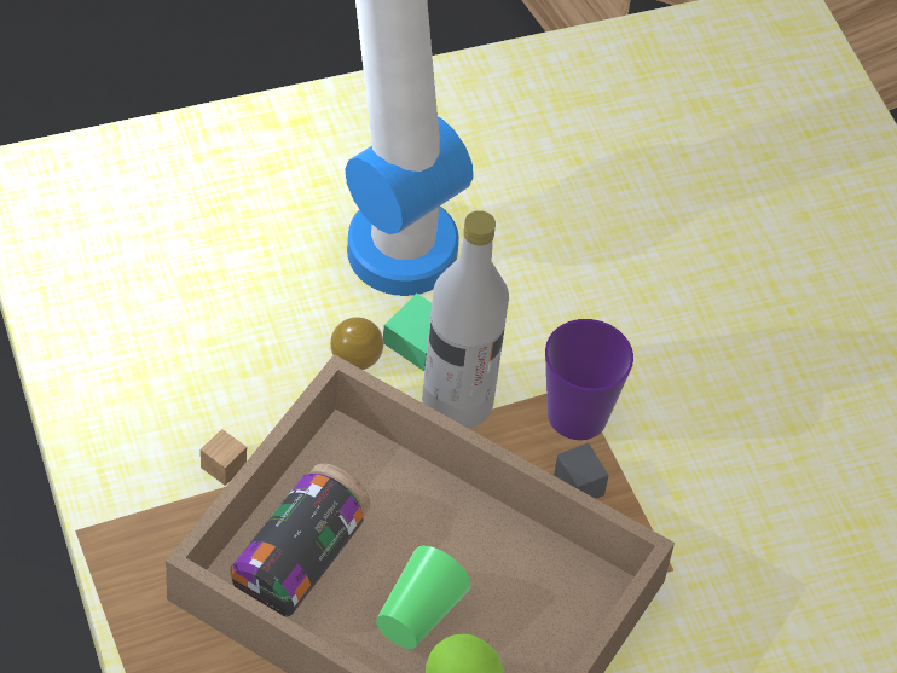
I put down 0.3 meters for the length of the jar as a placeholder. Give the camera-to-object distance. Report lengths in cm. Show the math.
True size ≈ 15.7 cm
Edges: (255, 599), (349, 475)
Apparent size = √((349 − 255)² + (599 − 475)²) = 156 px
Focal length ≈ 2540 px
Distance = focal length × true size / apparent size = 2540 × 15.7 / 156 = 255.6 cm
